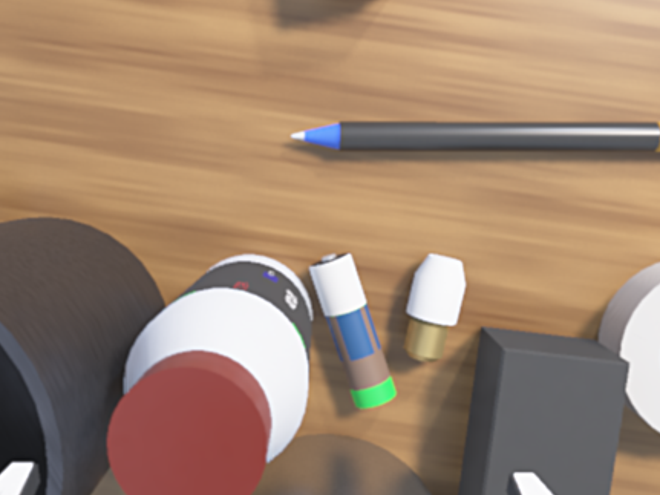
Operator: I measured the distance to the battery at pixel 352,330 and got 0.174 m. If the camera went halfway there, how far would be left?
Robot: 0.087 m
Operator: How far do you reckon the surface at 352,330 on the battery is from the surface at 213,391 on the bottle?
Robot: 0.078 m
